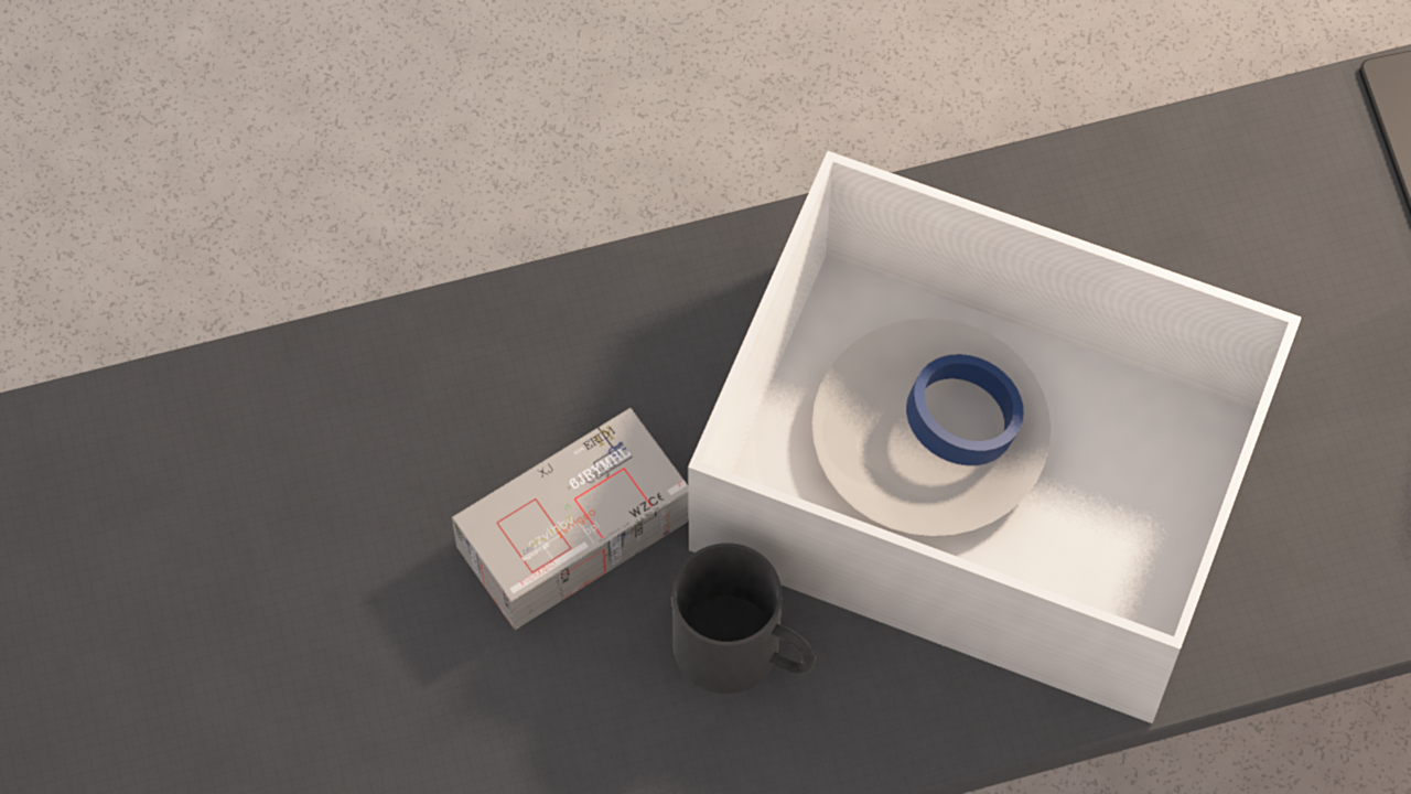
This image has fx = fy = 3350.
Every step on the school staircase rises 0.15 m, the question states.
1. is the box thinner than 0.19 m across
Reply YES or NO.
YES
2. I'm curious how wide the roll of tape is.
0.09 m
